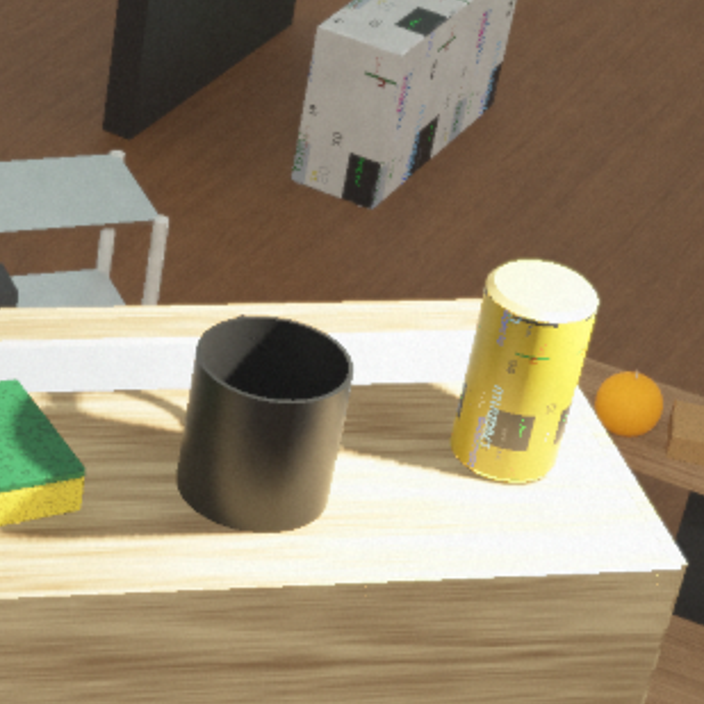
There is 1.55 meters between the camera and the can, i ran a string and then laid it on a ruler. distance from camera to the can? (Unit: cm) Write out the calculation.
Distance = 155.0 cm (your figure)
So the depth is 155.0 cm.
